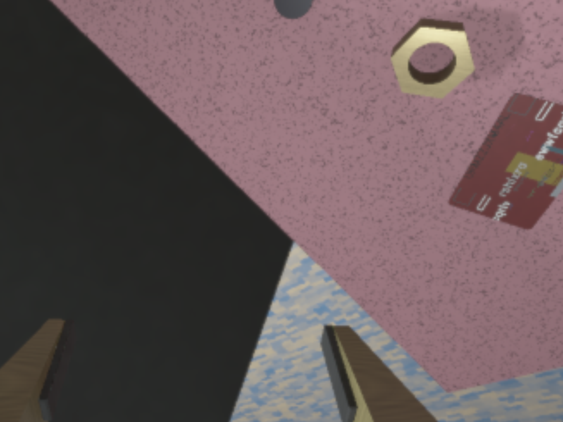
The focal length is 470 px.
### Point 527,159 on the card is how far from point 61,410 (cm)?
52.4 cm

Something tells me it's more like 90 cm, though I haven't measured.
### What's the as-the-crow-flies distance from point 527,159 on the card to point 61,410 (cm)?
52.4 cm

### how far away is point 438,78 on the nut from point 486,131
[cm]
5.2 cm

